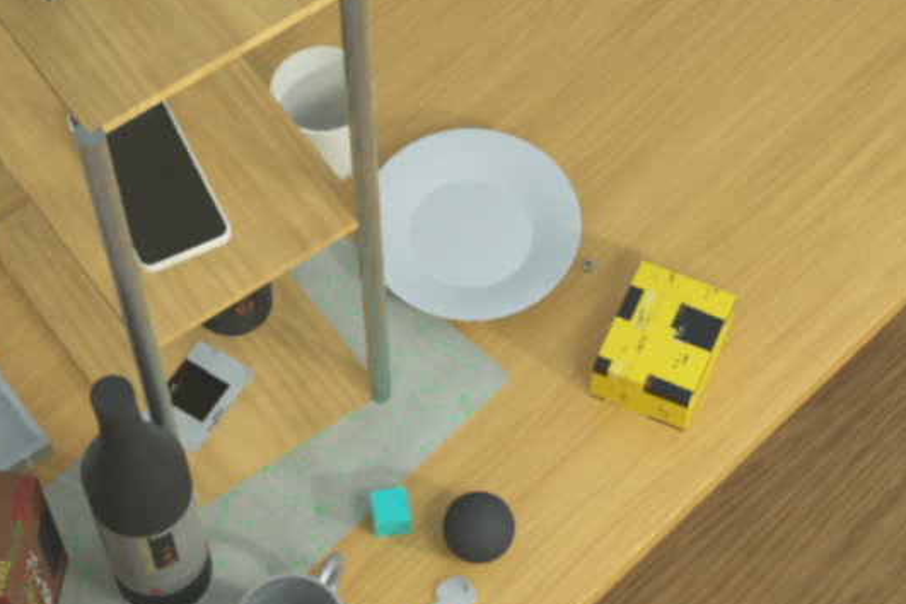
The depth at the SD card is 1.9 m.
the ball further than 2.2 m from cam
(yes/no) no
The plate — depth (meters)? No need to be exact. 2 m
